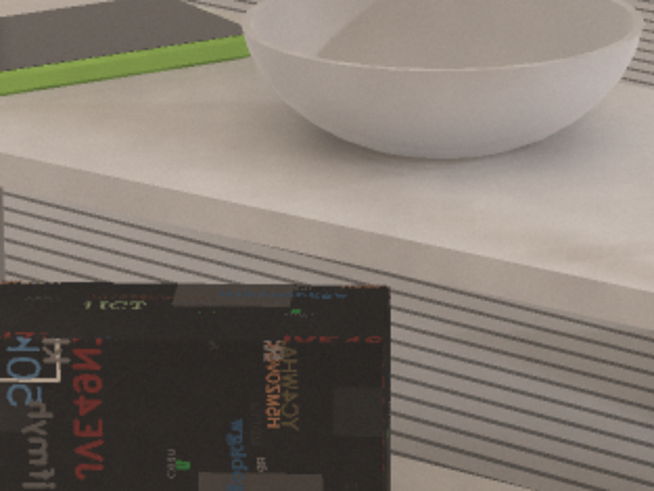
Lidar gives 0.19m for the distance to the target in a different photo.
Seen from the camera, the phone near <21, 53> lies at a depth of 1.45m.
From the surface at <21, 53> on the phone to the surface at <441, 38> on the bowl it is 0.14m.
